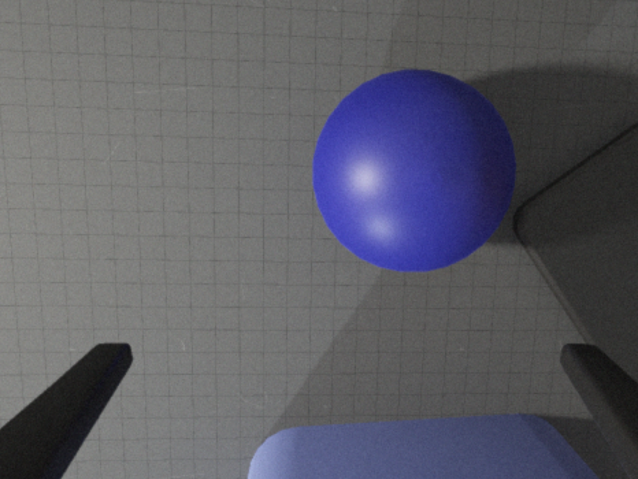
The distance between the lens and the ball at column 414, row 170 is 0.129 meters.
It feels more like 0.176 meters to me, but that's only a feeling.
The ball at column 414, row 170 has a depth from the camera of 0.129 meters.
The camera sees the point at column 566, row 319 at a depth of 0.208 meters.
